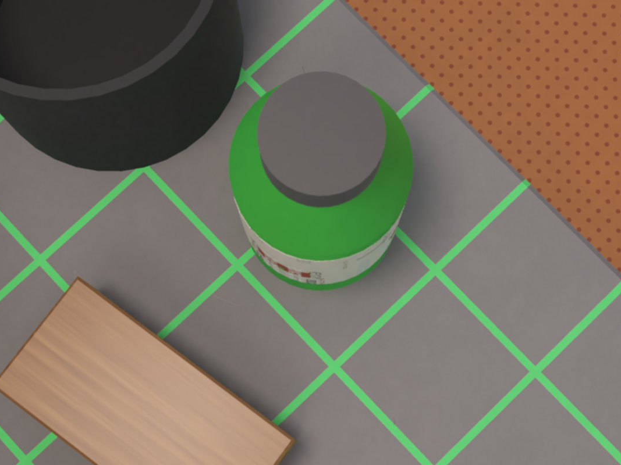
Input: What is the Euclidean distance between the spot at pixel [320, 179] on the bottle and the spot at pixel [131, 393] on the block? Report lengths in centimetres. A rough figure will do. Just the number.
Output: 10
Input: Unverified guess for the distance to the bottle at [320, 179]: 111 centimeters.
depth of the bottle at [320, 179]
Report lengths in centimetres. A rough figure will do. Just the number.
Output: 26
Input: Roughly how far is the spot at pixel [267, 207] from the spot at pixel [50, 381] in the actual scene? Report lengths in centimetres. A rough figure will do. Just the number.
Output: 9
